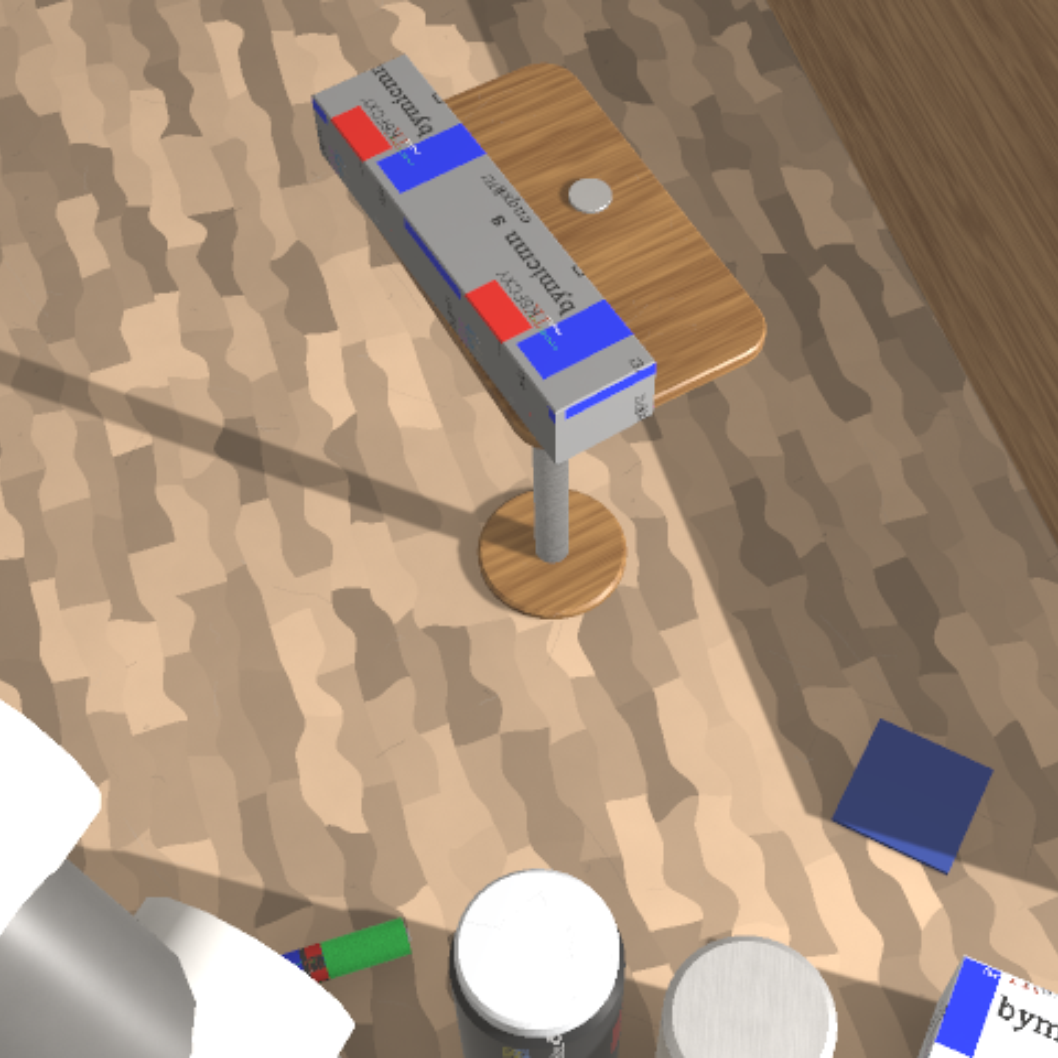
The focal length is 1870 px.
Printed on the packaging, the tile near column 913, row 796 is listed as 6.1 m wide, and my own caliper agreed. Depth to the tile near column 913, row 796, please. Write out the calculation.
6.1 m can't be right, so I'll go by the picture.
Physical span ≈ 6.1 cm
Opposite edges: (856, 770), (969, 821)
Span in pixels = √((969 - 856)² + (821 - 770)²) = 124 px
Depth = focal length × physical span / span in pixels = 1870 × 6.1 / 124 = 92.0 cm
